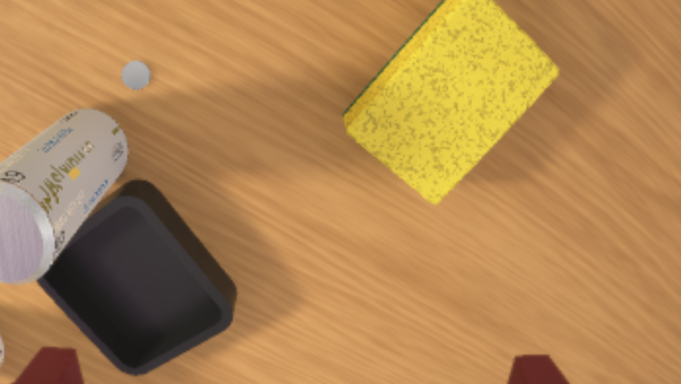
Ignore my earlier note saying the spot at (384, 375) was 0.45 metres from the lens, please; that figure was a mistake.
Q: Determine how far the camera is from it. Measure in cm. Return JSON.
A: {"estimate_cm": 43.7}
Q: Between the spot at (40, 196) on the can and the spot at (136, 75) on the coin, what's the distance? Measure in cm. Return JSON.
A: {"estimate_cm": 12.8}
